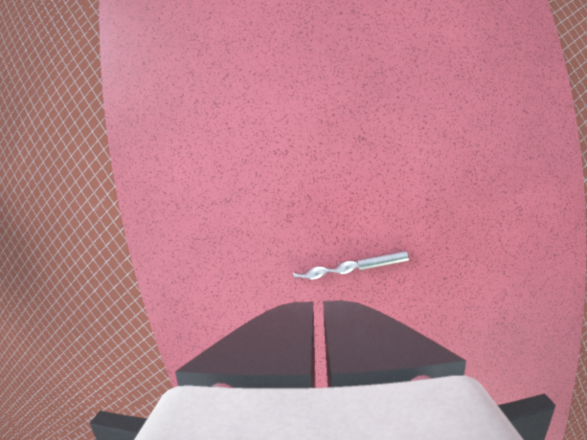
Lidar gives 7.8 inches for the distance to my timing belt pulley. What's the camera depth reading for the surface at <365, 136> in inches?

about 7.8 inches

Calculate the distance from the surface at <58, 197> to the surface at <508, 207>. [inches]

about 12.1 inches

